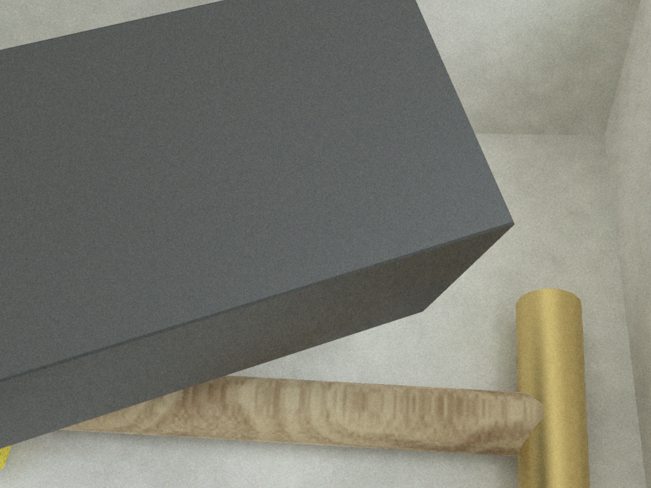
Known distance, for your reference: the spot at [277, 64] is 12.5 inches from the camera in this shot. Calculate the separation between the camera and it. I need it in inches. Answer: 12.5 inches
